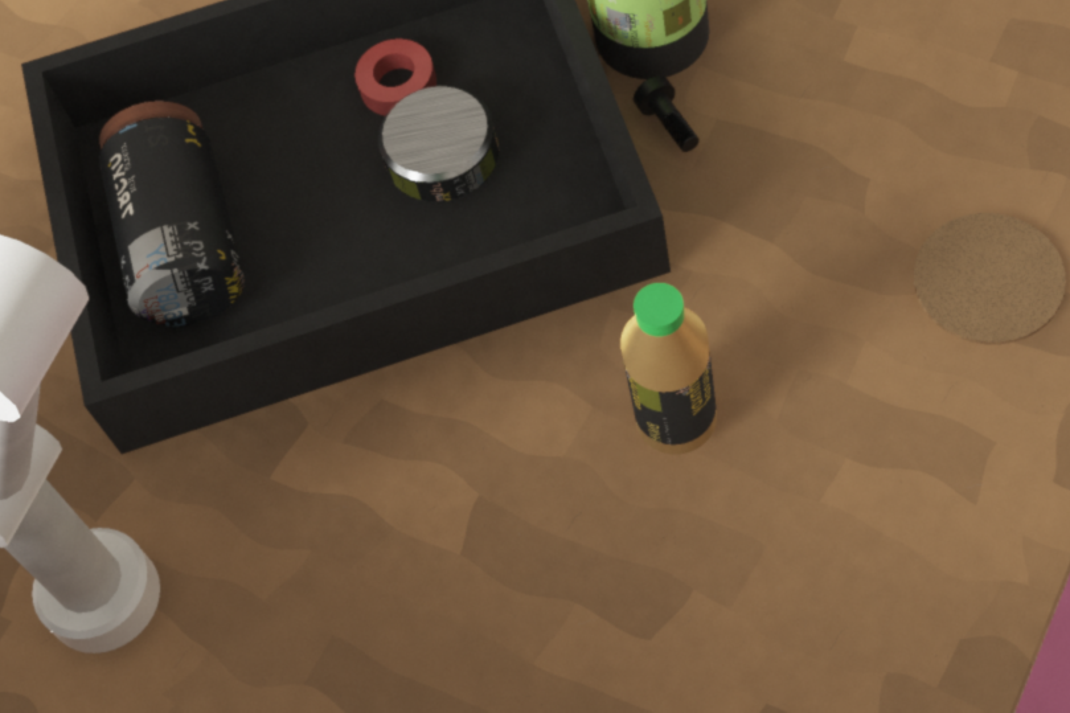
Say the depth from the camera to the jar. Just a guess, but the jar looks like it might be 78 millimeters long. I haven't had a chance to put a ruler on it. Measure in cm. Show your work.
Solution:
True size: about 16.4 cm
Edge pixels: (146, 102), (193, 323)
Apparent size = sqrt((193 - 146)^2 + (323 - 102)^2) = 226 px
Focal length: about 1850 px
Distance from the camera = focal length * true size / apparent size = 1850 * 16.4 / 226 = 134.2 cm
